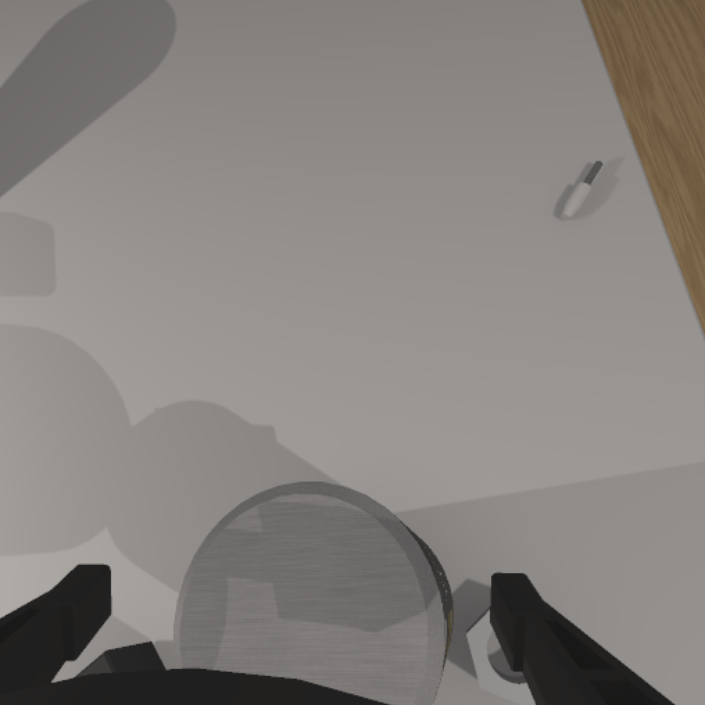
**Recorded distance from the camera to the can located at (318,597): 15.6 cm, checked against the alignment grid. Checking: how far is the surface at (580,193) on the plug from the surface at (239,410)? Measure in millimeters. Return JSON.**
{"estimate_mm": 233}

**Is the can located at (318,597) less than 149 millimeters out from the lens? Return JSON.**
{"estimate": false}

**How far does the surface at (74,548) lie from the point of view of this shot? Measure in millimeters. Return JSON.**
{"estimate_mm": 303}

